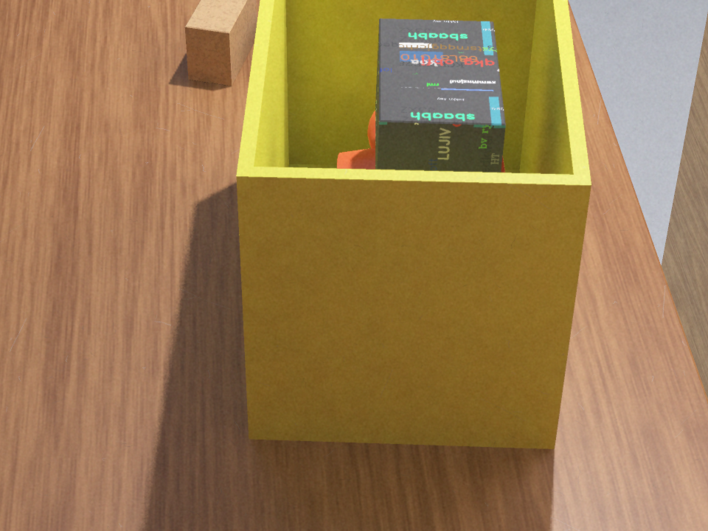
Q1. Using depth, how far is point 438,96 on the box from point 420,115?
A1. 1 in

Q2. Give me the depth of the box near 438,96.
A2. 38.7 in

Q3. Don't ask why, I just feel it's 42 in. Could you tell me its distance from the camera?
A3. 38.7 in

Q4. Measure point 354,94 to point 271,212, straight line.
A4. 12.5 in

